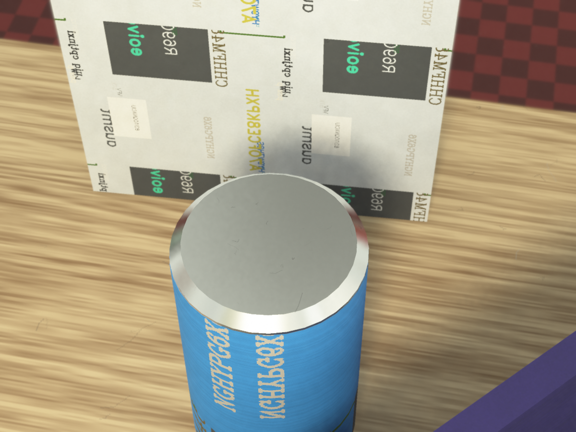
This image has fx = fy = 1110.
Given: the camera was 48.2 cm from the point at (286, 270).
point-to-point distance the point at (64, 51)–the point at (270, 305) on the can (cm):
23.7
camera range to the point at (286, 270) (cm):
48.2
